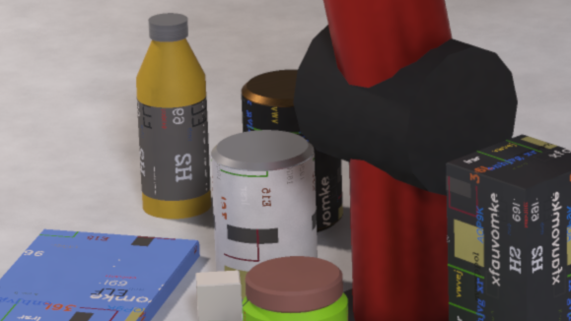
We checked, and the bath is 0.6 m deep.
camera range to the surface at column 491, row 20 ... 3.1 m
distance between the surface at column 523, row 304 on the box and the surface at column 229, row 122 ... 0.7 m
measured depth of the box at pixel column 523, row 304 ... 2.2 m
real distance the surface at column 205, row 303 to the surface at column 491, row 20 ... 0.7 m
